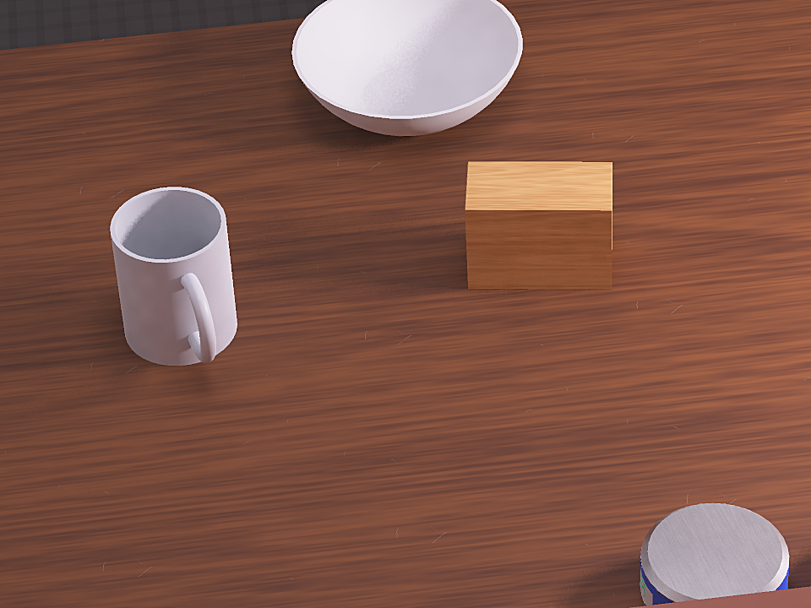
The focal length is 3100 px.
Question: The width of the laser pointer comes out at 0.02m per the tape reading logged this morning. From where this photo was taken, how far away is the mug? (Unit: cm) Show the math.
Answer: True size ≈ 7.1 cm
Edge pixels: (117, 282), (231, 270)
Apparent size = sqrt((231 - 117)^2 + (282 - 270)^2) = 115 px
Distance = focal length * true size / apparent size = 3100 * 7.1 / 115 = 191.4 cm
